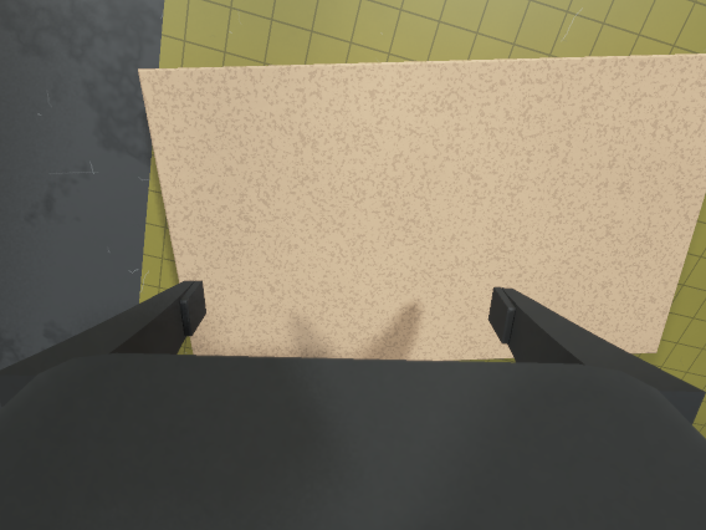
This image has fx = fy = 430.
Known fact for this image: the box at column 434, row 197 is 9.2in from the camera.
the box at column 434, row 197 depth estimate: 9.2in
